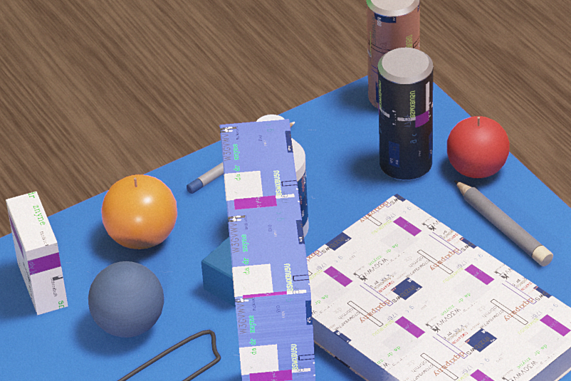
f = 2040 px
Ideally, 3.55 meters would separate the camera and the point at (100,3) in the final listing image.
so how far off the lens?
3.49 meters
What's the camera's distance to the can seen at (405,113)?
1.96 meters
